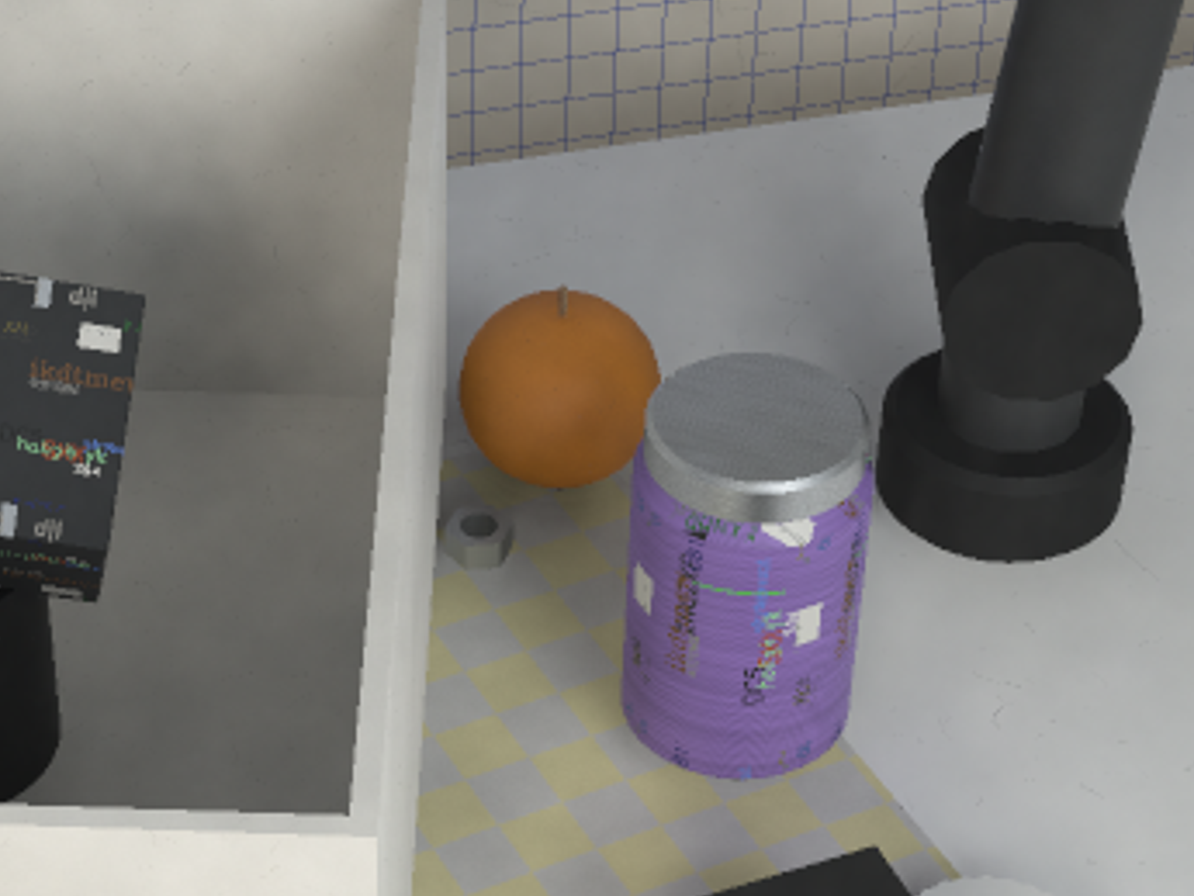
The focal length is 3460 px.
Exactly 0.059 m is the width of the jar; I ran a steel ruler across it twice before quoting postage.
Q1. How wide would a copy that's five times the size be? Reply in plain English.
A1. That would be 0.295 m.

